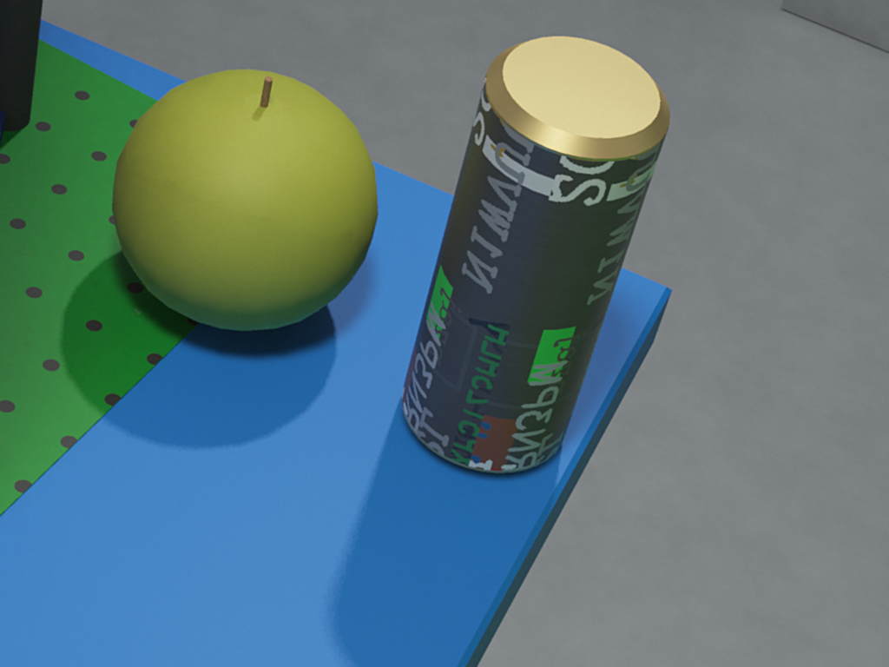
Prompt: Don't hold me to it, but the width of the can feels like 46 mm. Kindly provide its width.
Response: ~52 mm

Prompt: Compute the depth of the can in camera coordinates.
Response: ~682 mm

